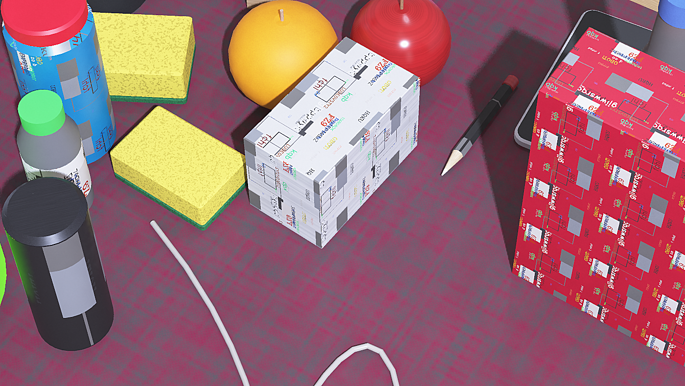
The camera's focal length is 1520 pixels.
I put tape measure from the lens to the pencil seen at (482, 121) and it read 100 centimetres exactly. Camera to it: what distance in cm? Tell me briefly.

Depth: 100 centimetres.

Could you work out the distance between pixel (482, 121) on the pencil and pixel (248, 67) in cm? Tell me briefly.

Straight line: 15.8 centimetres.

